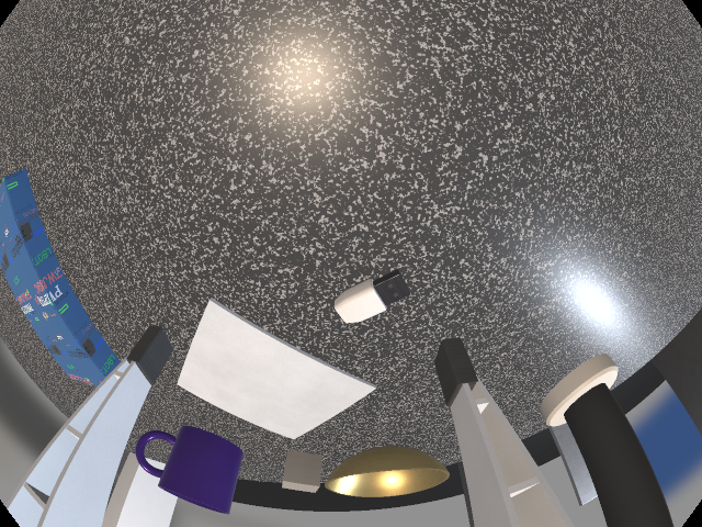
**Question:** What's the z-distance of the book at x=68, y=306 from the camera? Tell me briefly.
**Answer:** Measured from the camera, the book at x=68, y=306 is 11.7cm away.

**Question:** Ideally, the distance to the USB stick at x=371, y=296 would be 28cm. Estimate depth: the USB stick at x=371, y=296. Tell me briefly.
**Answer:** The range from the camera to the USB stick at x=371, y=296 is 10.7cm.

